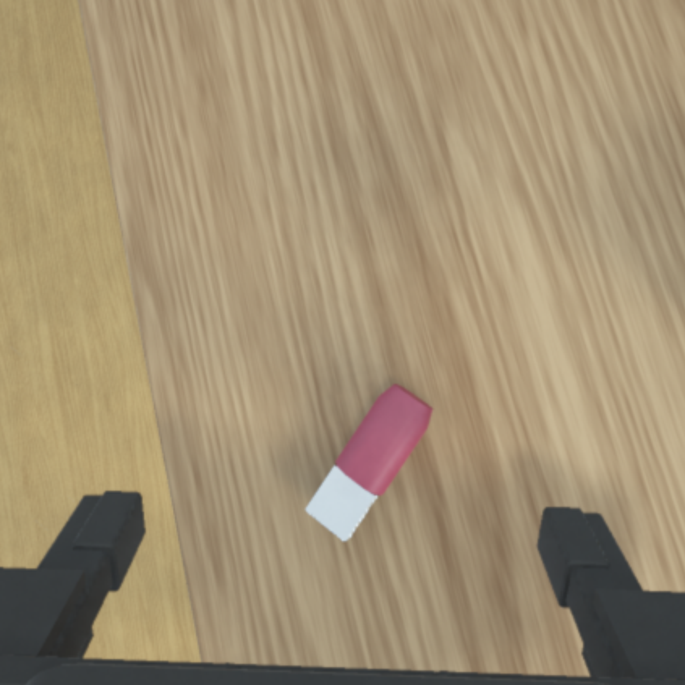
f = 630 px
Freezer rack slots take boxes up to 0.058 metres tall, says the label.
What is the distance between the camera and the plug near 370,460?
Roughly 0.195 metres.
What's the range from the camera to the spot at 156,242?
That's 0.239 metres.
